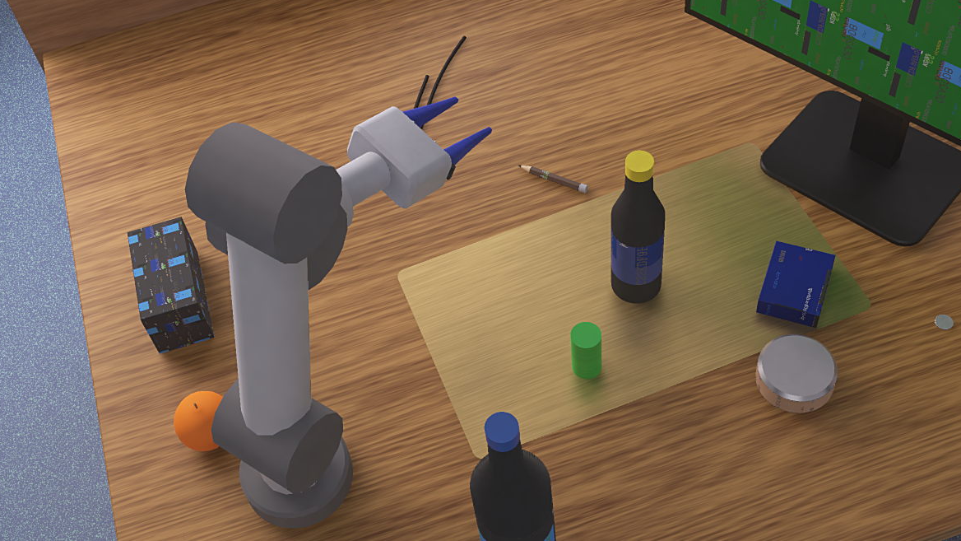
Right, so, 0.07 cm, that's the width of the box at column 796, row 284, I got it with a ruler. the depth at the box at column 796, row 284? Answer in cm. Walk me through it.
0.07 cm can't be right, so I'll go by the picture.
Physical size ≈ 6.8 cm
Opposite edges: (766, 275), (825, 291)
Size in the image = √((825 - 766)² + (291 - 275)²) = 61 px
Focal length ≈ 1230 px
Distance = focal length · physical size / size in the image = 1230 · 6.8 / 61 = 137.1 cm
